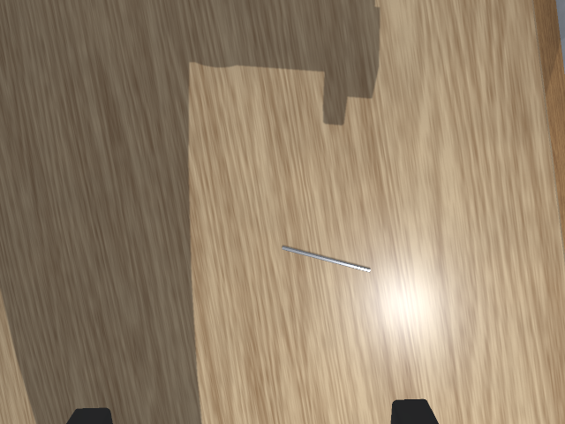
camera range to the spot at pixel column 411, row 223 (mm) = 344
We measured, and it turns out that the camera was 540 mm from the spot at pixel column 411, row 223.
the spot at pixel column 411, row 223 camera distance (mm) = 540
